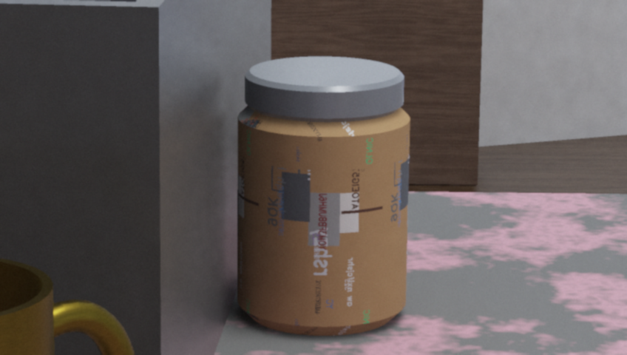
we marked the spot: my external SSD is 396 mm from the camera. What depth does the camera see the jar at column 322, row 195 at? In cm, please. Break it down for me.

Real size: about 12.2 cm
Edge pixels: (323, 56), (323, 335)
Size in the image = 335 - 56 = 279 px
Focal length: about 2150 px
Depth = focal length * real size / size in the image = 2150 * 12.2 / 279 = 94.0 cm
